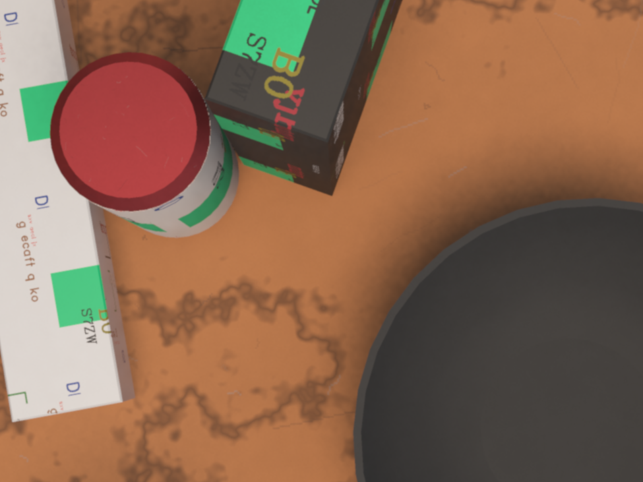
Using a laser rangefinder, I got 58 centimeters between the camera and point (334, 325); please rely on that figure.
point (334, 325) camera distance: 58 centimeters
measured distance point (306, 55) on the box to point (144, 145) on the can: 6.7 centimeters
